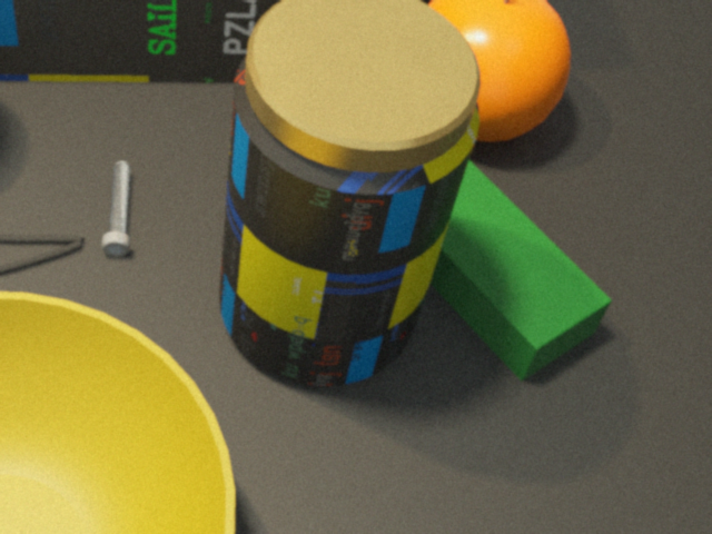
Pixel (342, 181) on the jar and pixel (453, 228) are 14.5 centimeters apart.
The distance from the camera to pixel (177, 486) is 42.3 centimeters.
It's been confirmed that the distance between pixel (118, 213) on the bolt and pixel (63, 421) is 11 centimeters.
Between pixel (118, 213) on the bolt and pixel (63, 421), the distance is 11 centimeters.
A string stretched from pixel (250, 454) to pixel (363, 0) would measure 18.5 centimeters.
